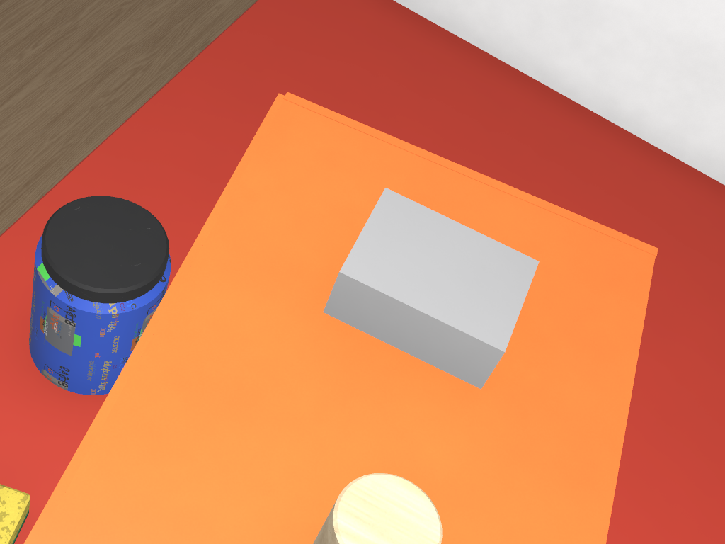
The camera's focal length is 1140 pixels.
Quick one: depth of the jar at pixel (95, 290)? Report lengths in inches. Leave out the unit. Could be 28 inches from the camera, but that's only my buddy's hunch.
28.7

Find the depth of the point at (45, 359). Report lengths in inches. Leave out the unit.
31.5

